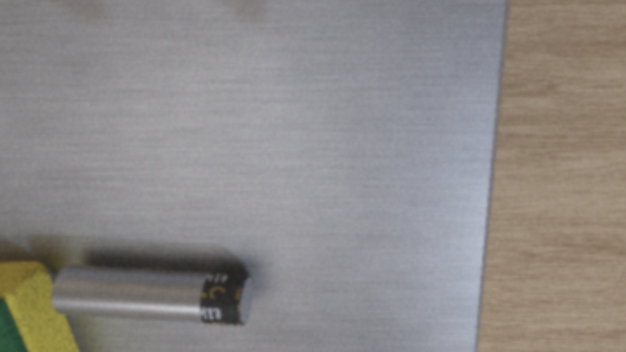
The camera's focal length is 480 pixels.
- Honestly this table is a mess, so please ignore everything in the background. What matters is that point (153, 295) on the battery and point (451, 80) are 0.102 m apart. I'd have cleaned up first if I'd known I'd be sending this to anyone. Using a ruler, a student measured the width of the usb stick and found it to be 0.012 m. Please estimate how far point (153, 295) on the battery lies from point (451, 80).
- 0.102 m
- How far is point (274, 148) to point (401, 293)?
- 0.06 m
